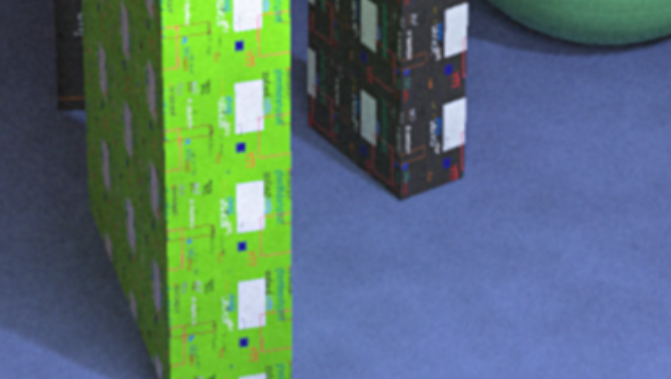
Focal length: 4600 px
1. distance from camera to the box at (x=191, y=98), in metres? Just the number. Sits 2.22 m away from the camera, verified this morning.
2.22
